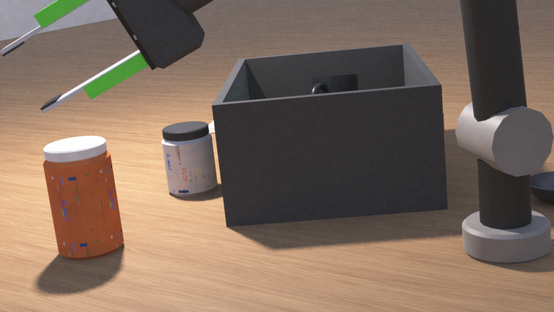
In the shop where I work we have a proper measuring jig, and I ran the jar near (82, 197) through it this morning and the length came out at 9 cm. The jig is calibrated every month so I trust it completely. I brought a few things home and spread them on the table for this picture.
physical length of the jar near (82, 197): 9 cm
